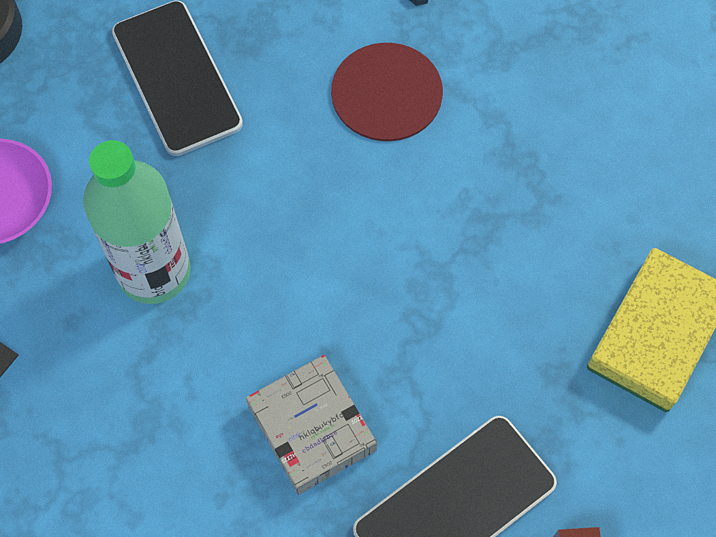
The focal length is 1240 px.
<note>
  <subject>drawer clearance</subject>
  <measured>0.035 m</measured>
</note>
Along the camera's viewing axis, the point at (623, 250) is 1.041 m out.
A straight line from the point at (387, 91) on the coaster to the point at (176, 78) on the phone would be 0.187 m long.
